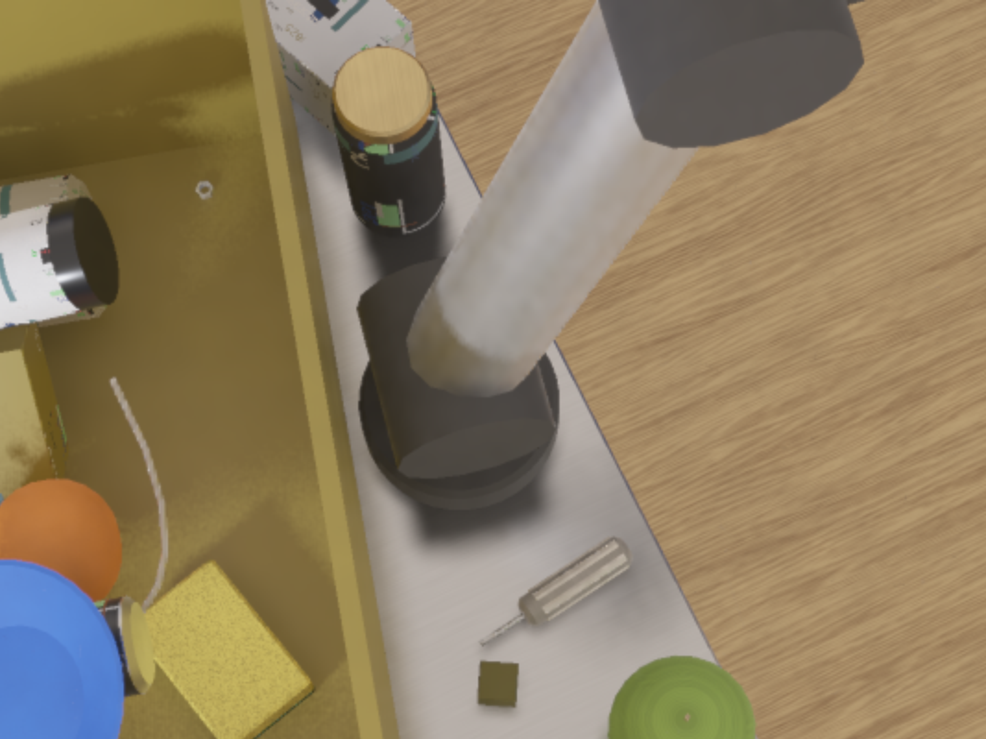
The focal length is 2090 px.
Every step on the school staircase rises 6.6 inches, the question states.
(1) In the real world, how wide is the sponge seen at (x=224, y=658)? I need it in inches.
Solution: 2.4
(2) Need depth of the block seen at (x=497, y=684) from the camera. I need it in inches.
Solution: 47.4
